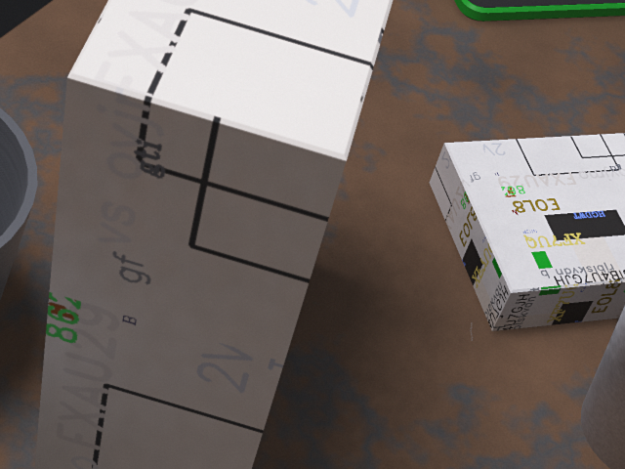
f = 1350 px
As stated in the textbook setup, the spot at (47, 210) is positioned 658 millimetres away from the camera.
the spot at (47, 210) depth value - 658 millimetres
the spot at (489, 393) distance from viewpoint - 638 millimetres
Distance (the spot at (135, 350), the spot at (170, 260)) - 47 millimetres
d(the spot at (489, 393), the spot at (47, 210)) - 231 millimetres
